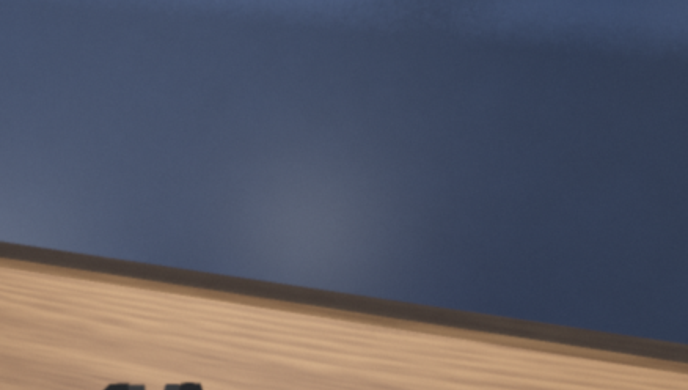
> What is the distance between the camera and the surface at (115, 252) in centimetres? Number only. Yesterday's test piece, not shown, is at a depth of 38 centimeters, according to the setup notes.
97.7
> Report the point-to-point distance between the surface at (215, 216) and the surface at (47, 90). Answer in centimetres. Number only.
29.9
